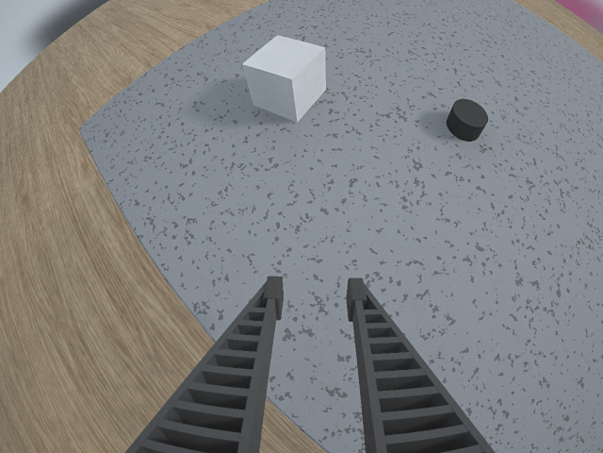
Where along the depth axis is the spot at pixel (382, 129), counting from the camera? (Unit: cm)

26.9 cm.

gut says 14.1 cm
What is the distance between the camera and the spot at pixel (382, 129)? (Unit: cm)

26.9 cm.

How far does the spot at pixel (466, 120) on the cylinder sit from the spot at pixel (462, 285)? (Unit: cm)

15.2 cm.

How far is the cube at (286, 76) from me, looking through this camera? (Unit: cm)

23.1 cm.

